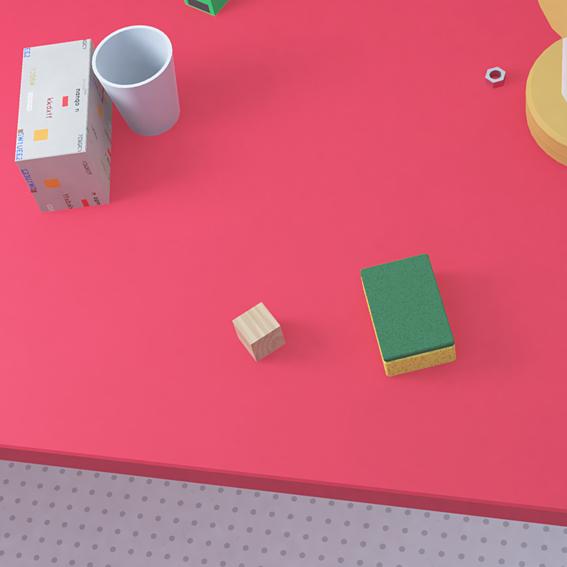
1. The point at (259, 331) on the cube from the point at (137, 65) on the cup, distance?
30.7 centimetres
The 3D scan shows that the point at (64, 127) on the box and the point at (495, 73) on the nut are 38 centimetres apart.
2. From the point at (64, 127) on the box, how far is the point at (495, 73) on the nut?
38 centimetres
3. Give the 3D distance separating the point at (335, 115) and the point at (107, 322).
27.7 centimetres
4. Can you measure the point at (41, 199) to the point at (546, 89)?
44.4 centimetres
